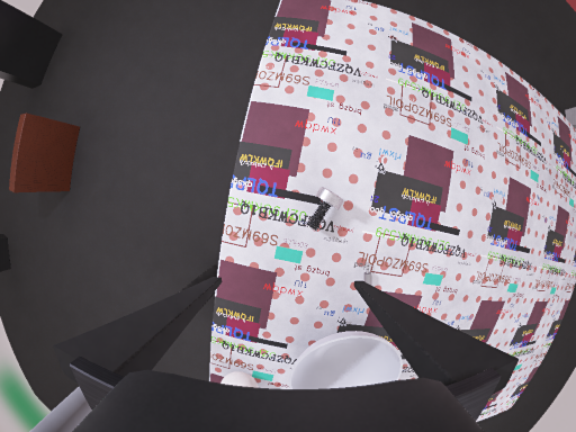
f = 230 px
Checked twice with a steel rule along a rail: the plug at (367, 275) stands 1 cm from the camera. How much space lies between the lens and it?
Roughly 26.4 cm. The 1 cm figure must have the wrong number or unit.
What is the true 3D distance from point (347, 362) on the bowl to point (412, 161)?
29.1 cm.
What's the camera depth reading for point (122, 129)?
91.8 cm.
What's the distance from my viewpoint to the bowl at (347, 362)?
28.3 cm.
